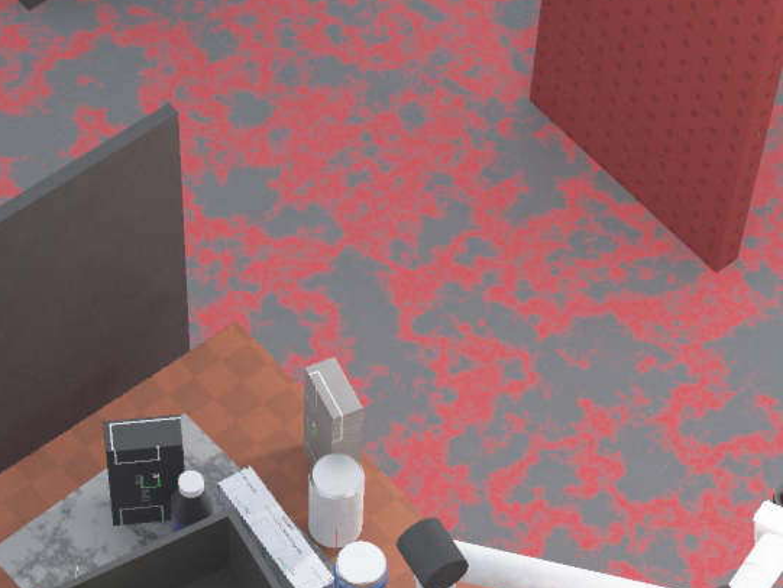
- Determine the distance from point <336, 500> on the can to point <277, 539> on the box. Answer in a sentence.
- I get 0.1 m.
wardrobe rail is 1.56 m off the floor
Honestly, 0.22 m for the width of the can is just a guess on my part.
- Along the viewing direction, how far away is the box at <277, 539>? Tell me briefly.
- 3.39 m.
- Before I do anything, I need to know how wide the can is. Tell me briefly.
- Approximately 0.06 m.
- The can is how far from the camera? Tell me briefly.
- About 3.33 m.
